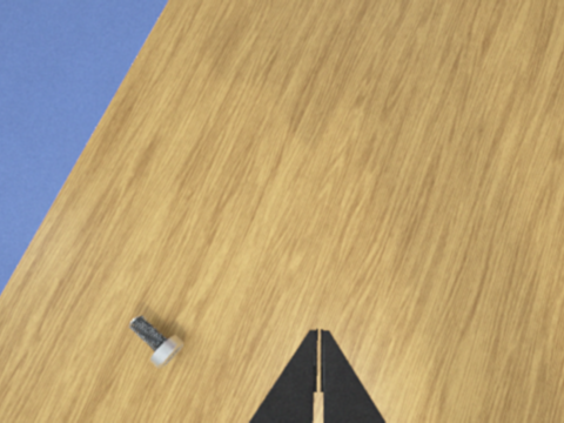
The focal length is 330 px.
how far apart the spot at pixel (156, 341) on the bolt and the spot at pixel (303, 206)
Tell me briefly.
approx 0.195 m
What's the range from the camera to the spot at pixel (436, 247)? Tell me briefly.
It's 0.327 m away.
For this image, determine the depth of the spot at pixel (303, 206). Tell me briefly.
0.355 m or so.
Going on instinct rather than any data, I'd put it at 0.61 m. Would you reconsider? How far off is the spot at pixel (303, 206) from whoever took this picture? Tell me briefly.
Its depth is about 0.355 m.
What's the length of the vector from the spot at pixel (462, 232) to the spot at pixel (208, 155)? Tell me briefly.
~0.288 m
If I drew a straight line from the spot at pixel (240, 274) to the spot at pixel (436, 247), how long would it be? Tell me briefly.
About 0.207 m apart.
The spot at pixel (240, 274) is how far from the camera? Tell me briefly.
0.351 m or so.
